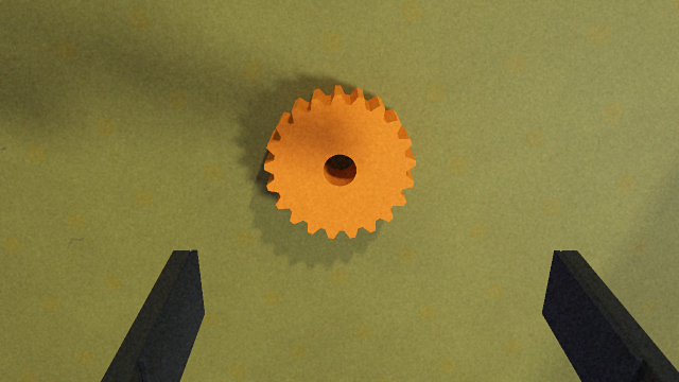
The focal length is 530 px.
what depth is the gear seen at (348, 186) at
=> Approx. 7.7 inches.
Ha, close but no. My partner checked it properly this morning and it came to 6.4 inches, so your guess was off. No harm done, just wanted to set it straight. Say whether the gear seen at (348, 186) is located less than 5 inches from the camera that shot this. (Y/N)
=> N.
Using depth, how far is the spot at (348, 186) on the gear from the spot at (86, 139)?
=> Approx. 3.5 inches.
